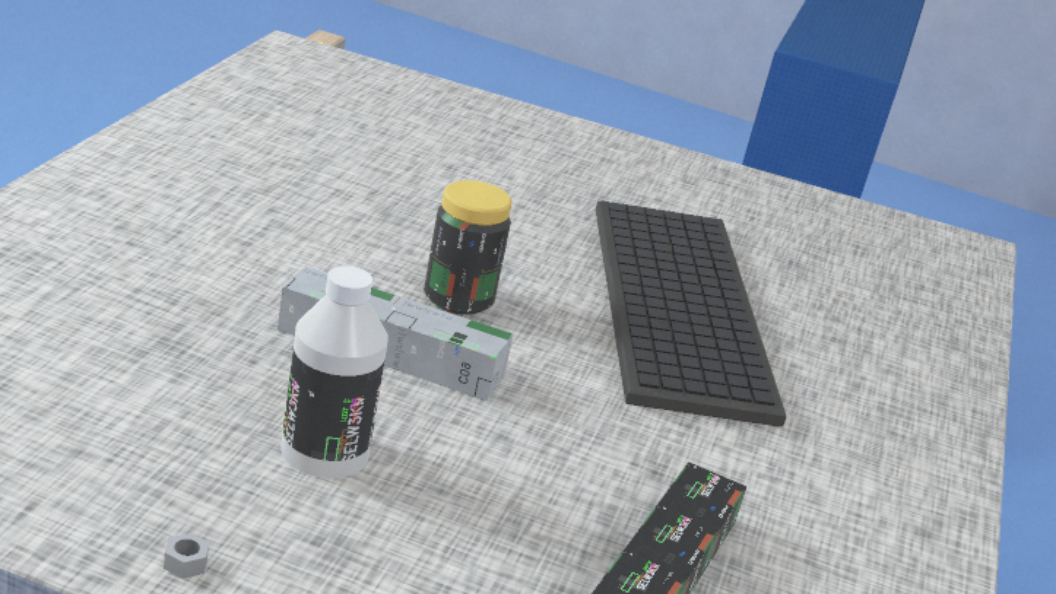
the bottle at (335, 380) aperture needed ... 2.4 inches.
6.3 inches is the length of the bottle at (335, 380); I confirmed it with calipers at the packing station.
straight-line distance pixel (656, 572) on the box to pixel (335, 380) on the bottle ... 10.2 inches.
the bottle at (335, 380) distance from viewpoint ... 40.6 inches.
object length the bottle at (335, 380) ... 6.3 inches.
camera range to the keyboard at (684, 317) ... 52.7 inches.
